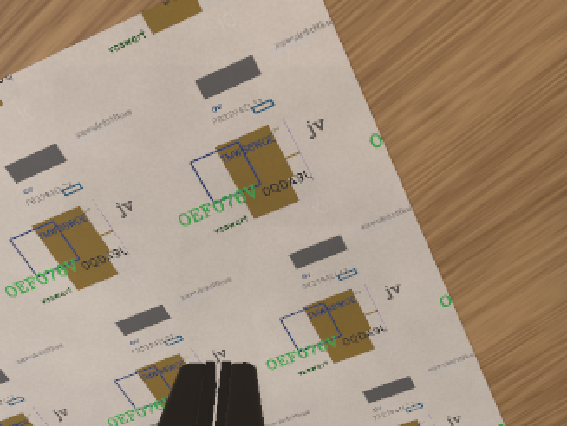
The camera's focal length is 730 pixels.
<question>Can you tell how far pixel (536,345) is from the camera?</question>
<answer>0.223 m</answer>
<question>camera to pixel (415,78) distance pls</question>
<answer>0.181 m</answer>
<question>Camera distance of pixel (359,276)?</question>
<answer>0.21 m</answer>
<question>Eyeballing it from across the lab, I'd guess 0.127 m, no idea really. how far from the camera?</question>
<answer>0.21 m</answer>
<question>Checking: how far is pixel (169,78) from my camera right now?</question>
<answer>0.181 m</answer>
